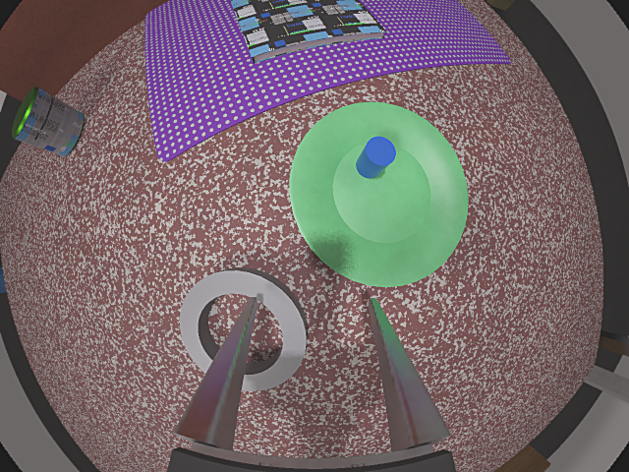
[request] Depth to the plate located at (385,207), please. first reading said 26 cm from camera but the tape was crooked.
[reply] About 20.1 cm
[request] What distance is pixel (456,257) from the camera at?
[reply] About 20.6 cm
